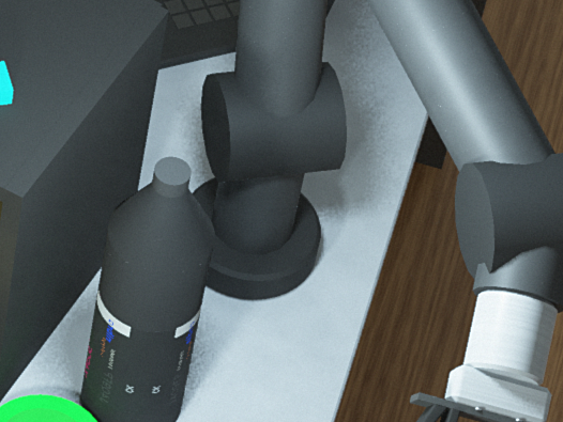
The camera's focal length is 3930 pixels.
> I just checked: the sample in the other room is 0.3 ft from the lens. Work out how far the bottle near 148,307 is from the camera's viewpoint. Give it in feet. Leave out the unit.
10.6
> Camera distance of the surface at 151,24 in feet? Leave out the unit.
10.8
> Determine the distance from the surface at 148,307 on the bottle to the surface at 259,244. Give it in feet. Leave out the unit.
0.9
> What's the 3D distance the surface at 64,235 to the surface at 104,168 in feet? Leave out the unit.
0.2
